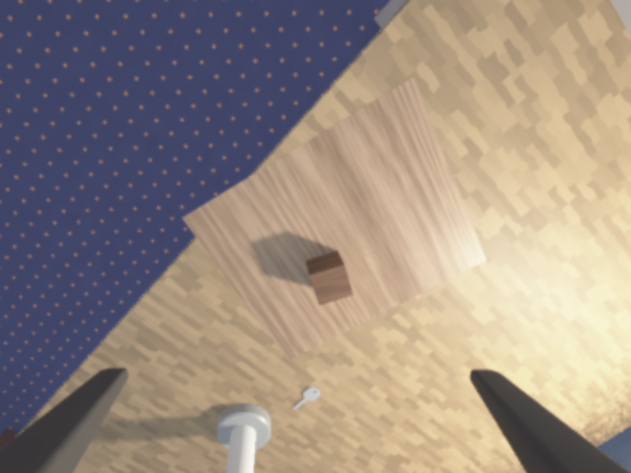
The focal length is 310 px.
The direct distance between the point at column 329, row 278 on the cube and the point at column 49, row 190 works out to 108.6 cm.
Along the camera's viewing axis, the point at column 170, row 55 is 88.9 cm out.
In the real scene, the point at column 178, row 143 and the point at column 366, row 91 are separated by 79.1 cm, point to point.
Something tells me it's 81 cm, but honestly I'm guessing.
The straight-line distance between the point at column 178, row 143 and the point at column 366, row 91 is 79.1 cm.
